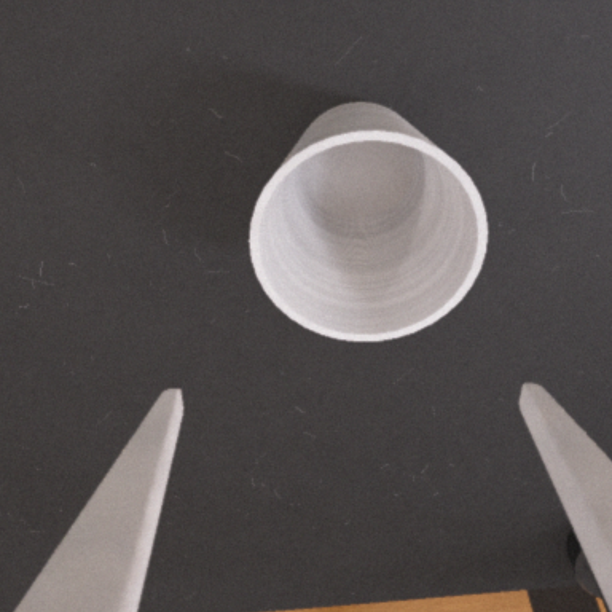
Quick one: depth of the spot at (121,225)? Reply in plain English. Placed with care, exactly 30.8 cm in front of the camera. The distance from the camera to the spot at (121,225) is 30.8 cm.
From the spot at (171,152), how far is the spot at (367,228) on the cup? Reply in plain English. The spot at (367,228) on the cup and the spot at (171,152) are 9.9 cm apart.
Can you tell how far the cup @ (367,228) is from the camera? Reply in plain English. Seen from the camera, the cup @ (367,228) lies at a depth of 29 cm.
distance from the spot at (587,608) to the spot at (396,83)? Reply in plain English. The direct distance between the spot at (587,608) and the spot at (396,83) works out to 162.5 cm.
